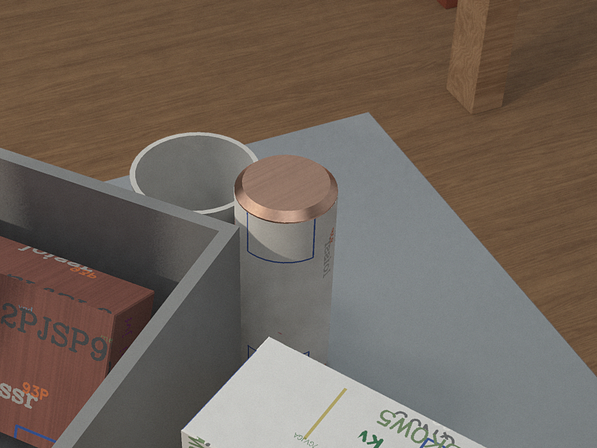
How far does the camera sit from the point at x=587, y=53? approx. 216.5 centimeters
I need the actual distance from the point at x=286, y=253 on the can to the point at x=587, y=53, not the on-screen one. approx. 172 centimeters
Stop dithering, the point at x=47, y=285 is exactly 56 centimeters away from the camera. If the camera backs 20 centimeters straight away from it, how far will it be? 76 centimeters
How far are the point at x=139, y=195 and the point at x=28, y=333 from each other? approx. 8.8 centimeters
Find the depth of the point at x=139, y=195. approx. 57.9 centimeters
